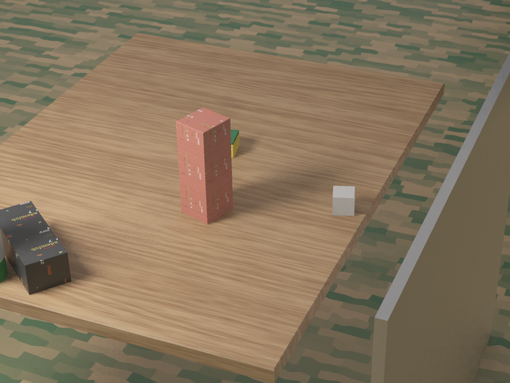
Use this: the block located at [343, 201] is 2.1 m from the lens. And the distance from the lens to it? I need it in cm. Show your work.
Distance from the camera = 210.0 cm (given)
Answer: 210.0 cm
